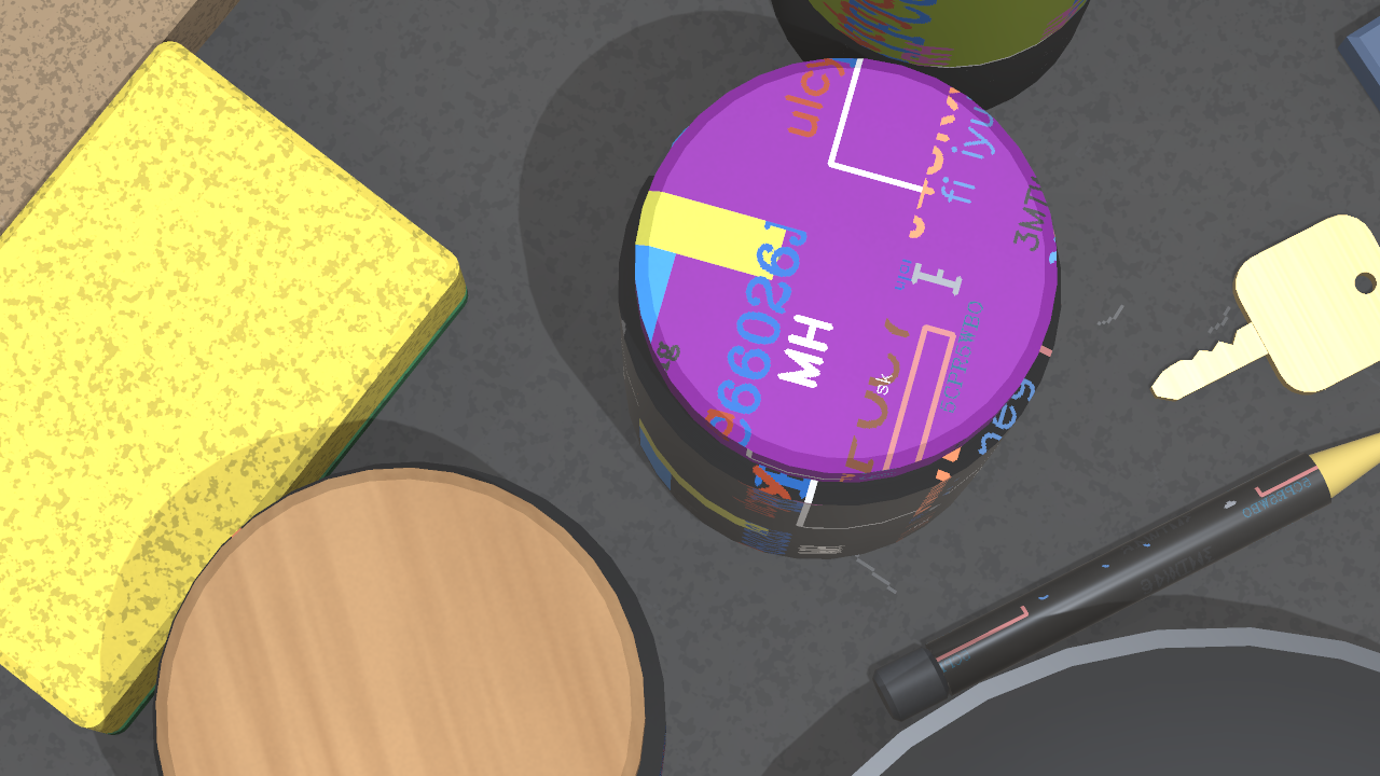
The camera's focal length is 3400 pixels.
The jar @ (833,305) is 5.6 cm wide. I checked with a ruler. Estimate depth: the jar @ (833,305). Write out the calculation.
Actual size = 5.6 cm, as given
Edge pixels: (619, 308), (1060, 308)
Size in pixels = 1060 - 619 = 441 px
Distance = focal length * actual size / size in pixels = 3400 * 5.6 / 441 = 43.2 cm
